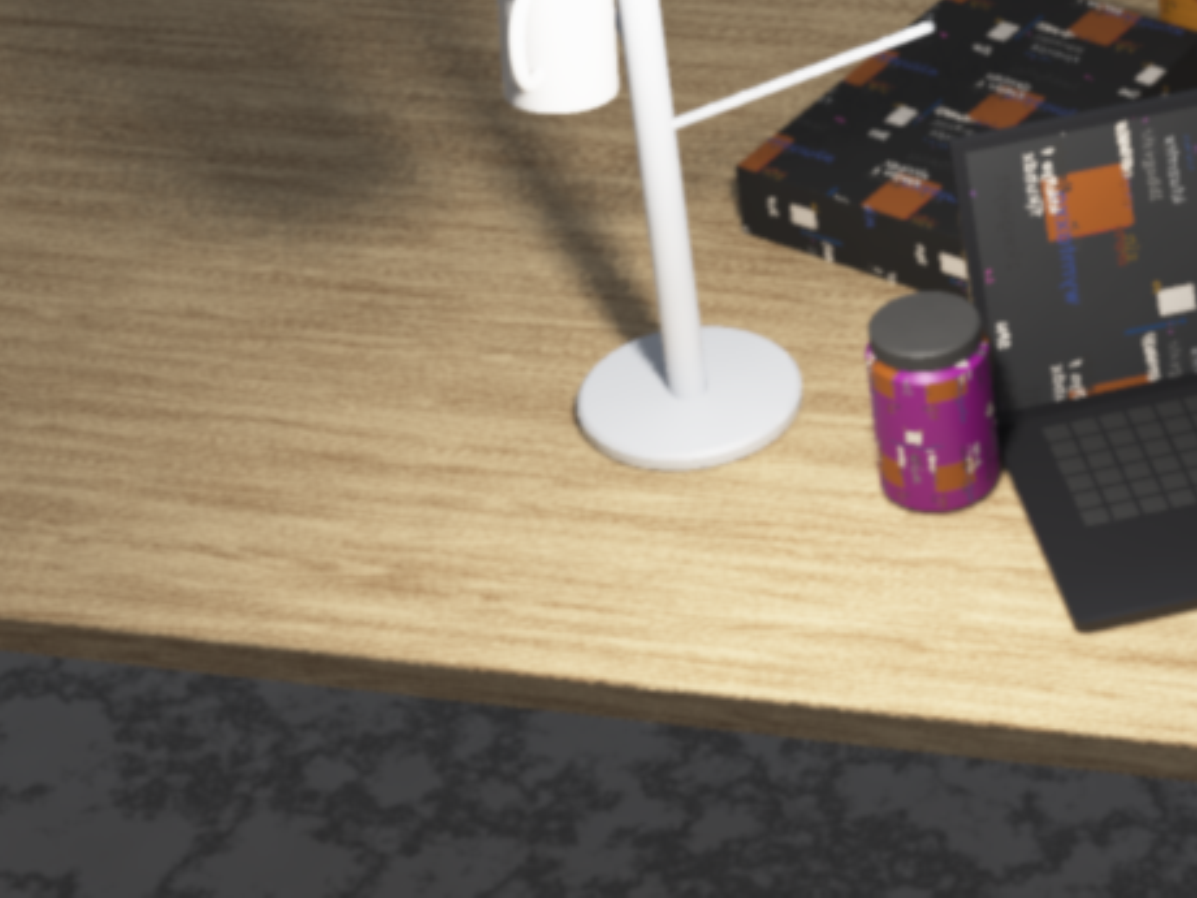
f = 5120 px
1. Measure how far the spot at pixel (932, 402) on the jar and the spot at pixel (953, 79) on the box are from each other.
1.4 ft.
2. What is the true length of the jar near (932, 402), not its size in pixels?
0.5 ft.
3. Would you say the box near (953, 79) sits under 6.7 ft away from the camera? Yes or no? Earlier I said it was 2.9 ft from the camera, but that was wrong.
No.
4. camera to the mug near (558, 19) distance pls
10.3 ft.
